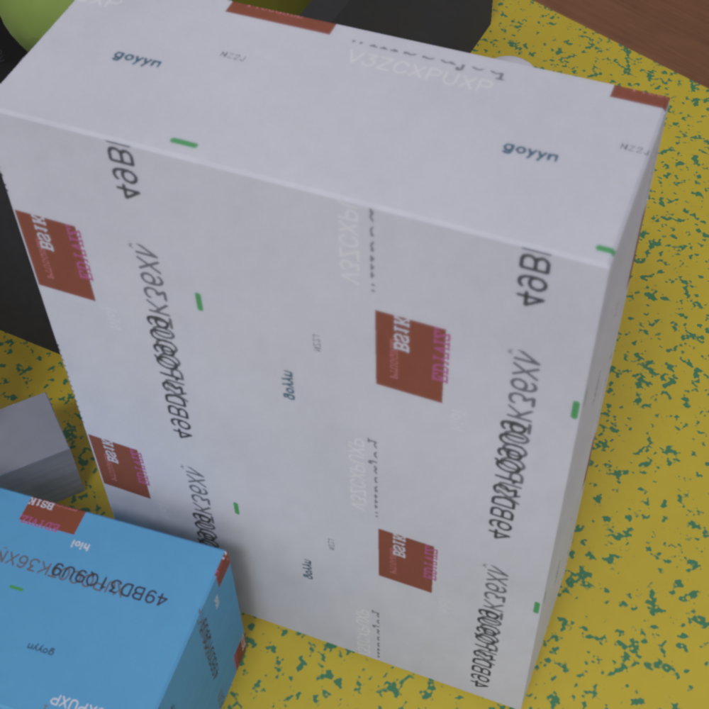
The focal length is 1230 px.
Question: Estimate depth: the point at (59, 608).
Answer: The distance from the camera to the point at (59, 608) is 15 inches.

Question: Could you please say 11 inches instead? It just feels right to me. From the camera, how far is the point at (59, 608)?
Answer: Relative to the camera, the point at (59, 608) sits at a depth of 15 inches.

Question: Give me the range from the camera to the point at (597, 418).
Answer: Relative to the camera, the point at (597, 418) sits at a depth of 15 inches.

